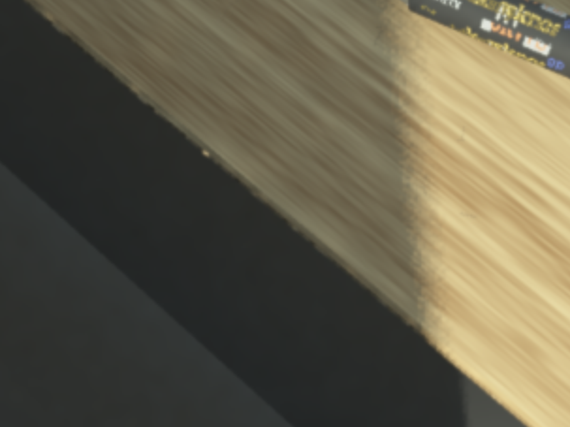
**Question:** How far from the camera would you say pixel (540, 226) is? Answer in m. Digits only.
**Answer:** 0.254

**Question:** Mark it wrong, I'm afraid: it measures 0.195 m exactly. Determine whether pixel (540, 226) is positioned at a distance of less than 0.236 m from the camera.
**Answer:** yes

